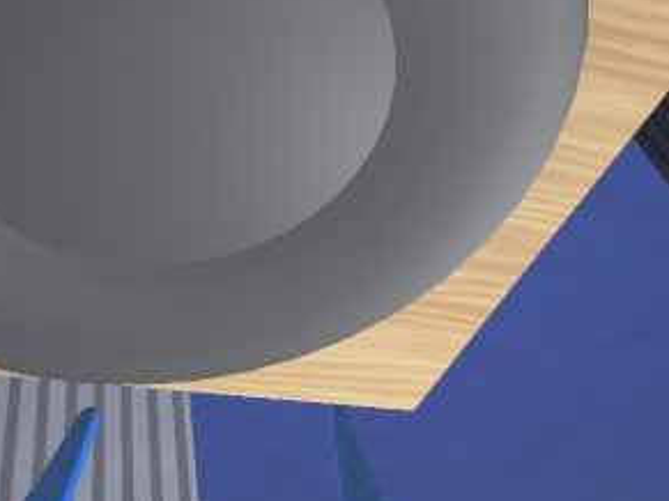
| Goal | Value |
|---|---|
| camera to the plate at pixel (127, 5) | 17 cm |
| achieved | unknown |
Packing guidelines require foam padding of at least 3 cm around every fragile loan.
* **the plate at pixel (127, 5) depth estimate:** 21 cm.
